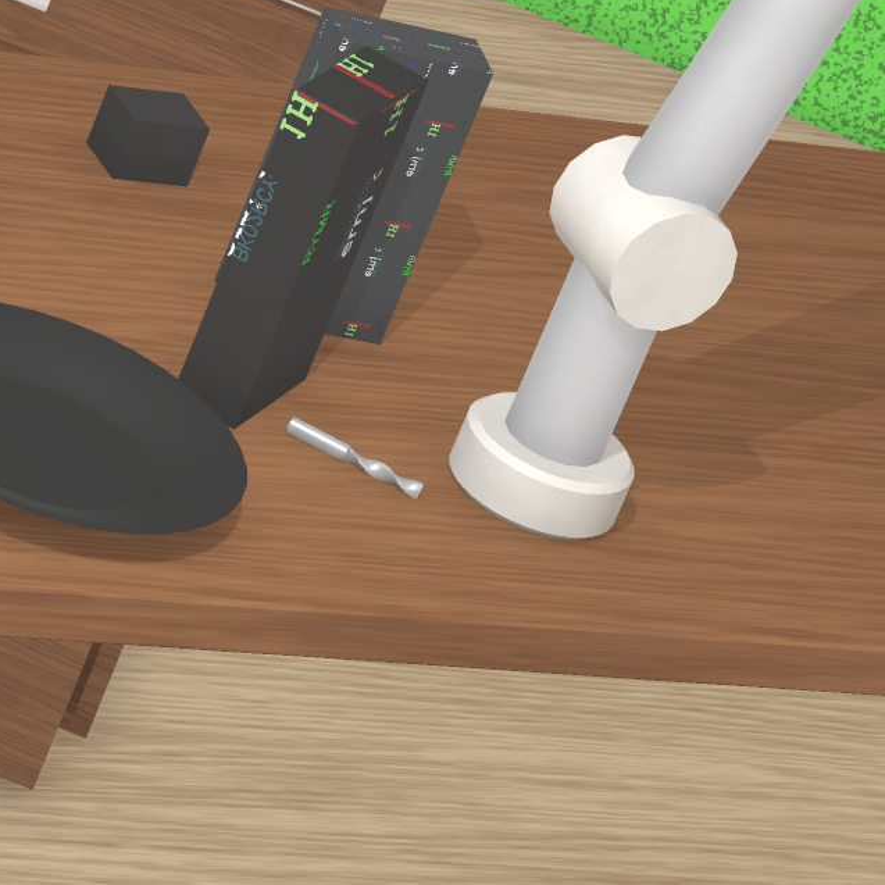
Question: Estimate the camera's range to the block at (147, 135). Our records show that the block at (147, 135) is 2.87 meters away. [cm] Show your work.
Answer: Distance ≈ 287.0 cm, as given
There's nothing to calculate: the depth is 287.0 cm.
